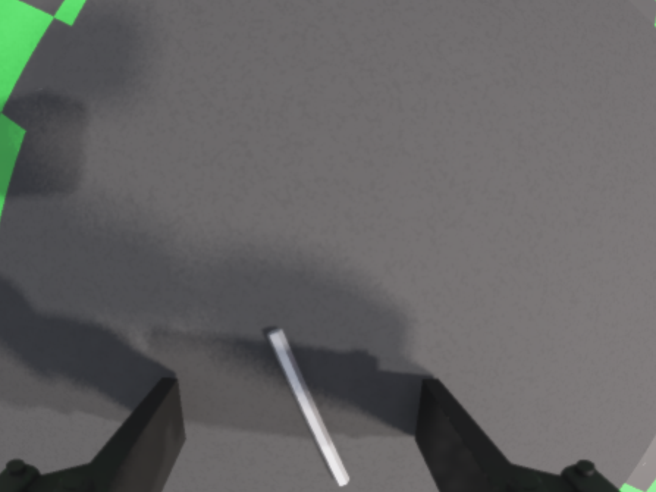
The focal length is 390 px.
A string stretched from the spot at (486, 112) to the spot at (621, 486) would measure 19.6 cm.
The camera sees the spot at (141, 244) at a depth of 10.8 cm.
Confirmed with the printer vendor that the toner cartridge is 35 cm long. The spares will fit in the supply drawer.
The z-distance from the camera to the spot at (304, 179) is 10.9 cm.
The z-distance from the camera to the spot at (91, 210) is 10.6 cm.
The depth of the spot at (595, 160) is 11.4 cm.
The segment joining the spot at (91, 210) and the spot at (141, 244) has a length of 2.1 cm.
